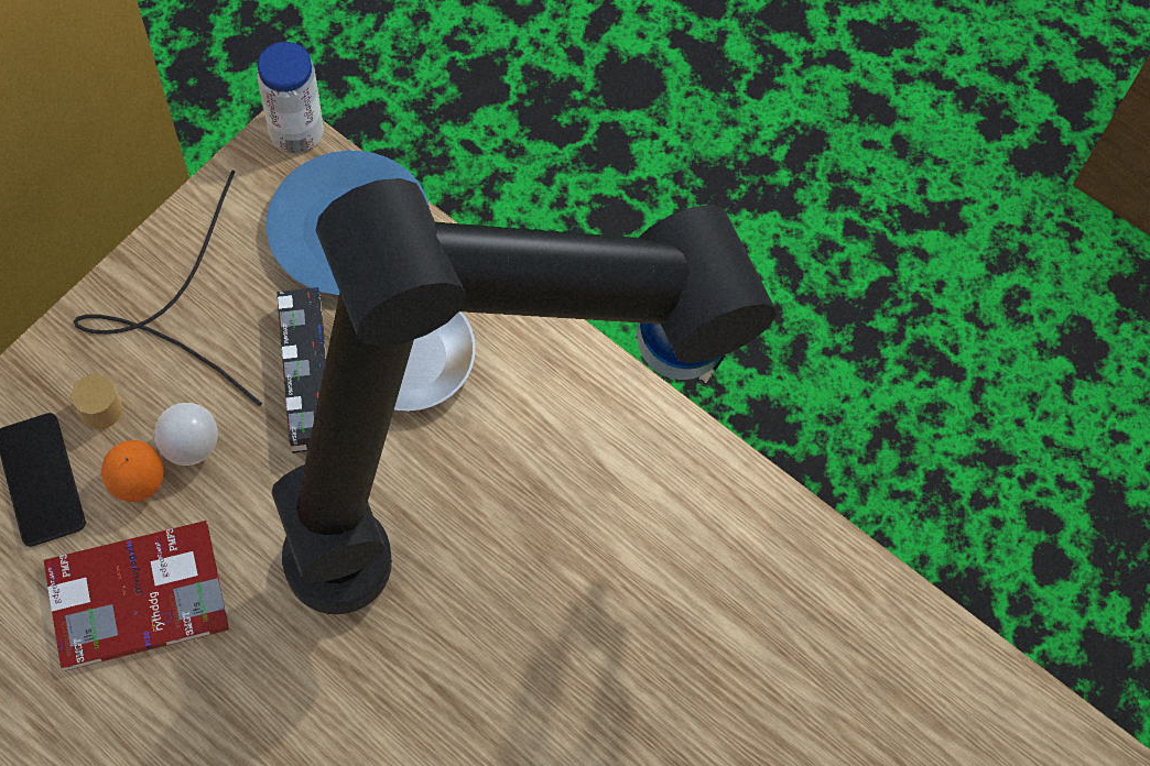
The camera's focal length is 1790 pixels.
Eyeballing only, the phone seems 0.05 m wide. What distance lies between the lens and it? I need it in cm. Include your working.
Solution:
Actual span ~ 7.0 cm
Edges: (8, 488), (71, 471)
Span in pixels = sqrt((71 - 8)**2 + (488 - 471)**2) = 65 px
Depth = focal length * actual span / span in pixels = 1790 * 7.0 / 65 = 192.8 cm
